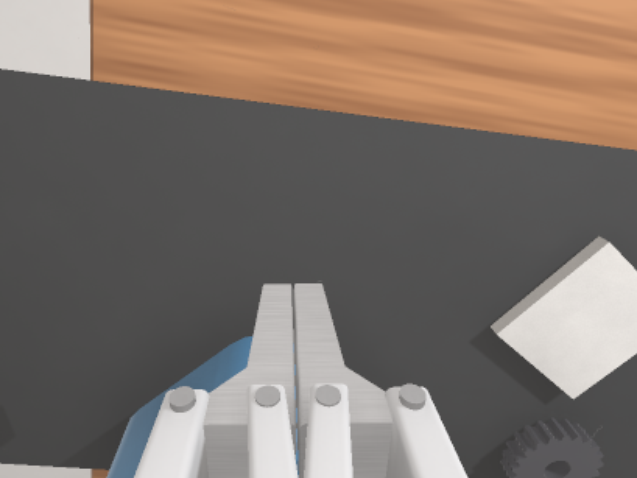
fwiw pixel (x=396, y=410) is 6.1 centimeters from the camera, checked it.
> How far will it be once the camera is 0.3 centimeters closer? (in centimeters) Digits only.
5.8
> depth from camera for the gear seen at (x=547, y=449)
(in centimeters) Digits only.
19.3
